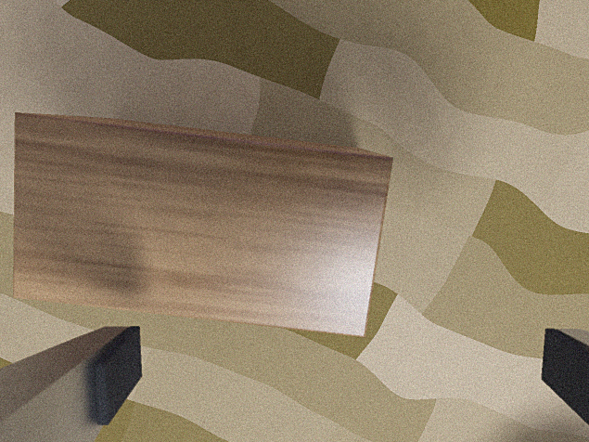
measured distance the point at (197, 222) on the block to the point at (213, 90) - 8.9 cm
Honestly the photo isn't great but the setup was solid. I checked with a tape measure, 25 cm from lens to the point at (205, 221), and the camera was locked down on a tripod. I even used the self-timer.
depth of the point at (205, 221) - 25 cm
